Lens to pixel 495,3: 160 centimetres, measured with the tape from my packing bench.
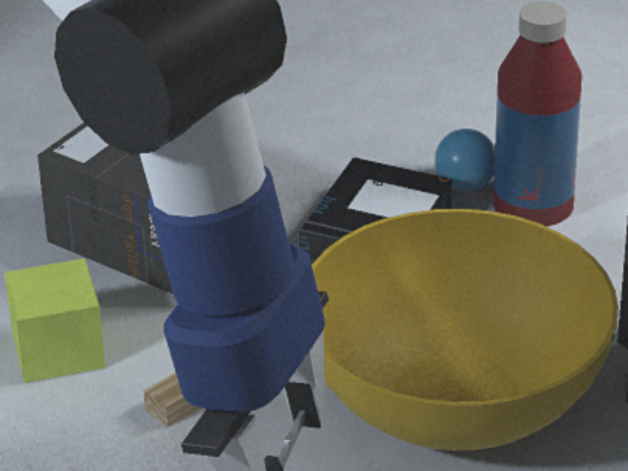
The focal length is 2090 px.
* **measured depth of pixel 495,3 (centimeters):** 160
